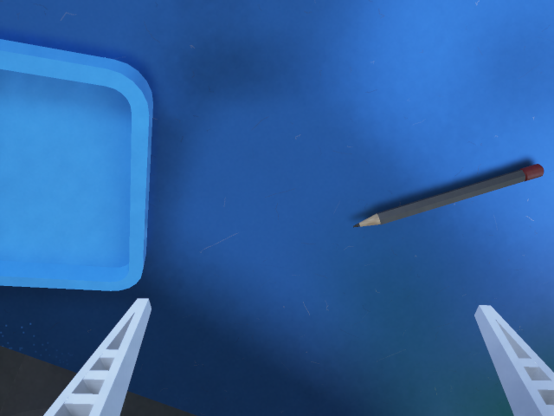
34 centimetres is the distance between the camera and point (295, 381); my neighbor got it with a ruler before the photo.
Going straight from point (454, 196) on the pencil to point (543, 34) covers 9 centimetres.
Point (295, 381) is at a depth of 34 centimetres.
